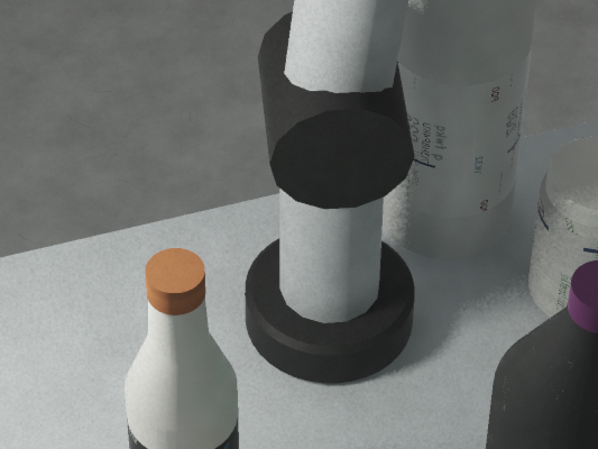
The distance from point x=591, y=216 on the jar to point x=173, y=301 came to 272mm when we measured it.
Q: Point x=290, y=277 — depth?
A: roughly 1122mm
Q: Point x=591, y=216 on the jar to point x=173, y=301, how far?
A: 272mm
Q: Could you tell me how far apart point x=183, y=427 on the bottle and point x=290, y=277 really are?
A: roughly 170mm
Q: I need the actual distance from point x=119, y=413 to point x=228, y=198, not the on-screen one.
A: roughly 1108mm
